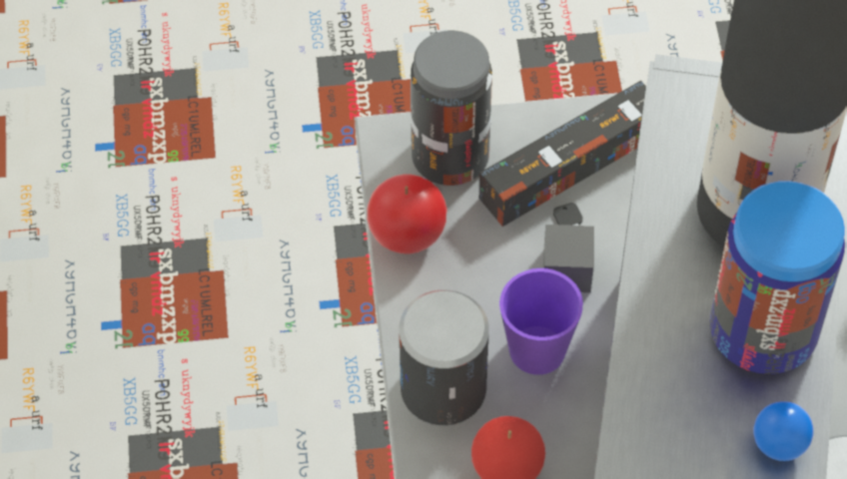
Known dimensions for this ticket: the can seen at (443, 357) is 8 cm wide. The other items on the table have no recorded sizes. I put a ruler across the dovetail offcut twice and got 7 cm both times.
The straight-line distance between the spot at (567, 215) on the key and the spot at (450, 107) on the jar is 18 cm.
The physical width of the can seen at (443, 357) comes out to 8 cm.
